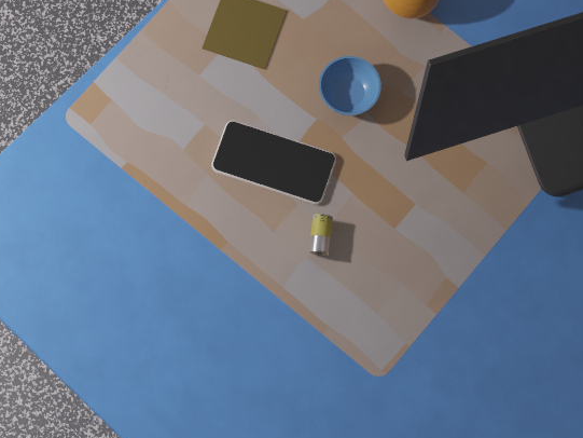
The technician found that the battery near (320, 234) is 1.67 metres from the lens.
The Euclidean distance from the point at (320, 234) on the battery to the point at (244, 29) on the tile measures 0.22 metres.
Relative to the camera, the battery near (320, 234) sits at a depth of 1.67 metres.
